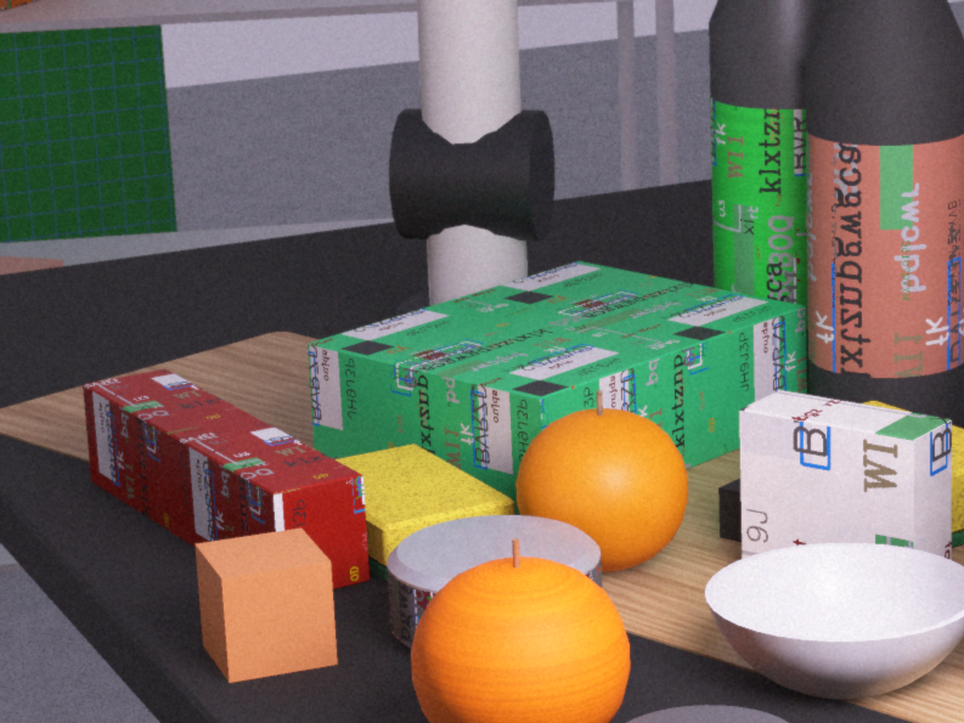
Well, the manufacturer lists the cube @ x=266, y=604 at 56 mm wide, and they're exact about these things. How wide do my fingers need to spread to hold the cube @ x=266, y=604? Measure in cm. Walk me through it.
Actual size ≈ 5.6 cm (given)
No estimate is needed, so the answer is 5.6 cm.
